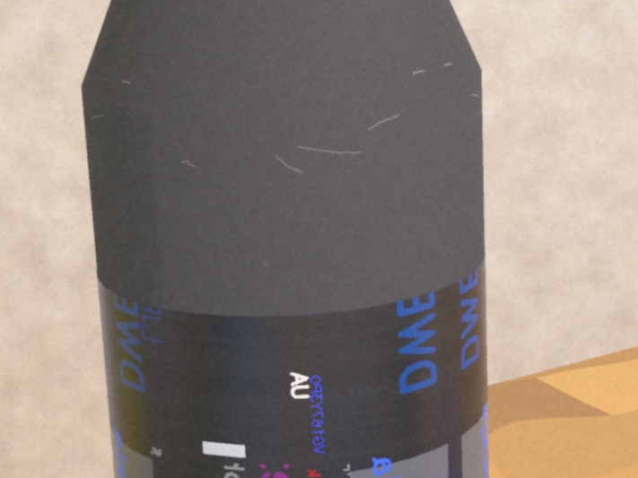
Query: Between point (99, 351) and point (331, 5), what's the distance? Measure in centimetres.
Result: 239.6 centimetres
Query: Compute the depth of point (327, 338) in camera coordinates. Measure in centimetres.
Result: 28.9 centimetres
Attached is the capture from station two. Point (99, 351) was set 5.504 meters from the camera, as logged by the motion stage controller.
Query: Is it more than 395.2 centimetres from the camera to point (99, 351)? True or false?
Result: True
